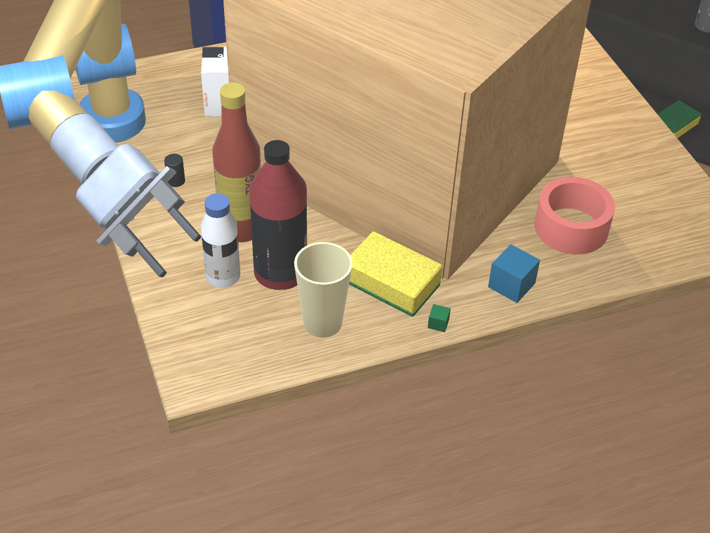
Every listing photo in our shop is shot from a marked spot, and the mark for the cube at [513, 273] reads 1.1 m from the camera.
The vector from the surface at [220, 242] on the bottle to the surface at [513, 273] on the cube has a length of 0.28 m.
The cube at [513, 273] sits 1.1 m from the camera.
